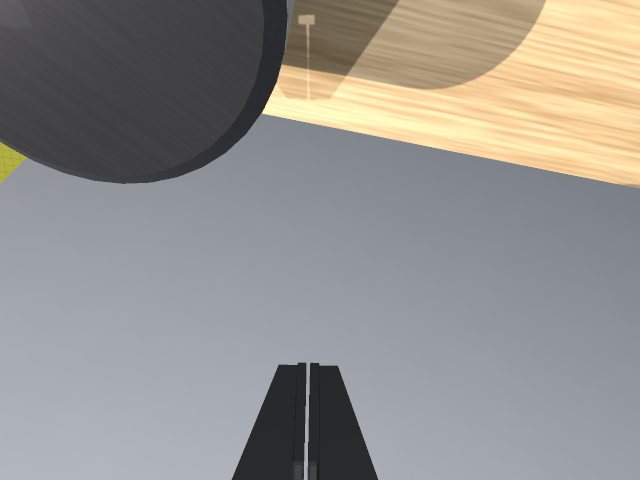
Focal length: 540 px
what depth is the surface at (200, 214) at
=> 762 millimeters
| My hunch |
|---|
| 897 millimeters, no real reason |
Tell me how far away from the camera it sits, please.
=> 762 millimeters
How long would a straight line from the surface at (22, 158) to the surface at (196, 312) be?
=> 876 millimeters
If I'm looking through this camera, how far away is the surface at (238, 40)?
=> 99 millimeters
